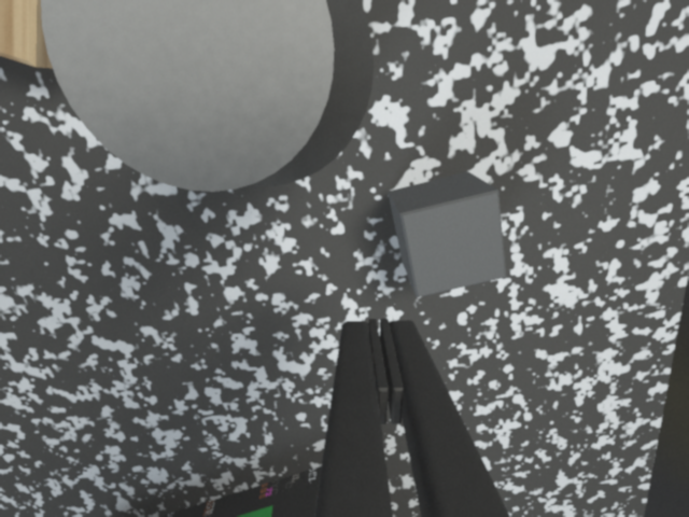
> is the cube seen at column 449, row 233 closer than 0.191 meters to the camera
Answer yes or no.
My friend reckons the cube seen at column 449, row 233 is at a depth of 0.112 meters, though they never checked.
yes
